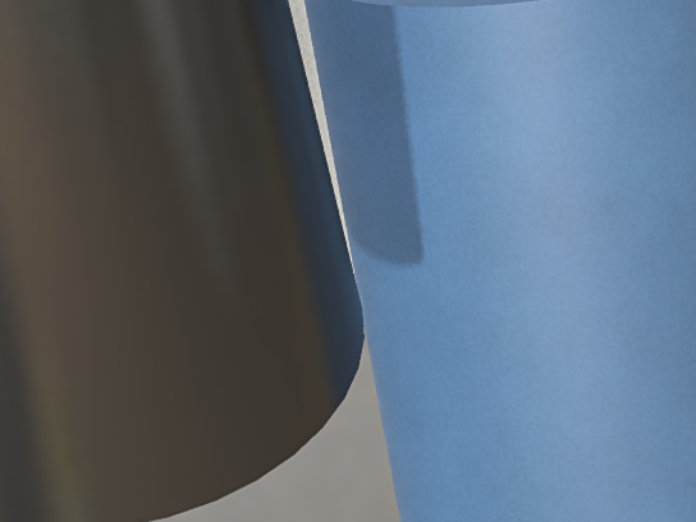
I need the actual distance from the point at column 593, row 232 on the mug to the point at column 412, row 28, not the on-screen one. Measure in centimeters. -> 4
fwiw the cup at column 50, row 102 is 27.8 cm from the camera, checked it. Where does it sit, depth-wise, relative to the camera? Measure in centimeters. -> 27.8
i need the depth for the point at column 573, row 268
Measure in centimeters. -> 35.6
